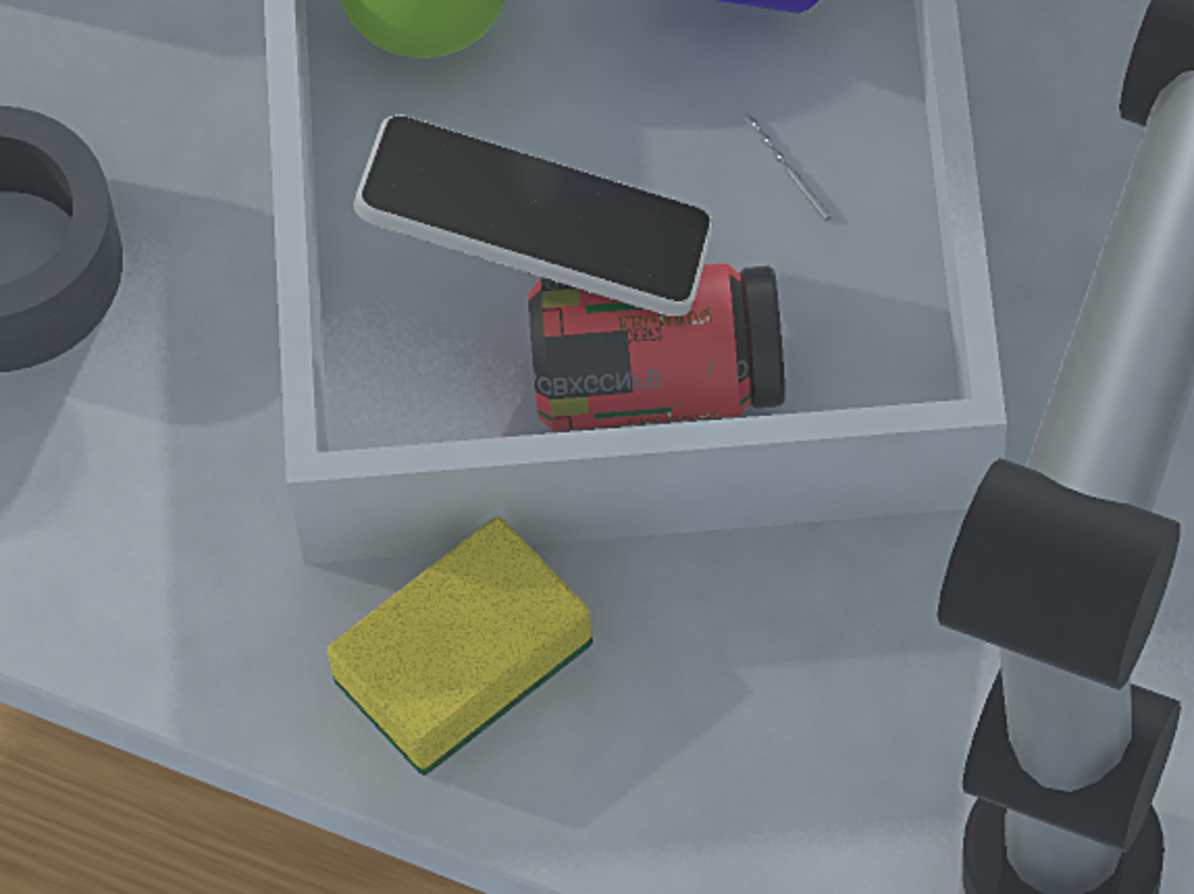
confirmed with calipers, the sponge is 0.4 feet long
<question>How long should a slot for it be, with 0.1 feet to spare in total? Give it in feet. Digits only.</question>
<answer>0.5</answer>
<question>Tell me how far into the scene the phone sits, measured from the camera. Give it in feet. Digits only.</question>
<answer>8.9</answer>
